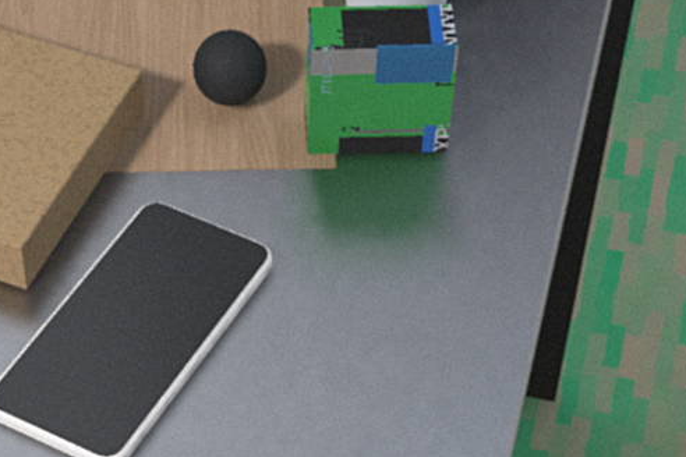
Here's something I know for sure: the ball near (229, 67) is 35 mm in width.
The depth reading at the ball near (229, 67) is 965 mm.
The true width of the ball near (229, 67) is 35 mm.
